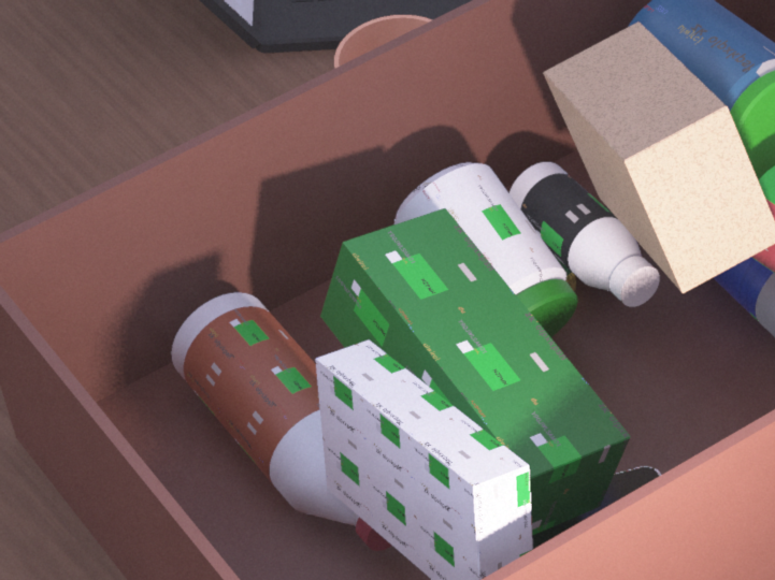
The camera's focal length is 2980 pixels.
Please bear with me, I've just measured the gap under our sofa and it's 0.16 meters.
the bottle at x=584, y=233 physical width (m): 0.04
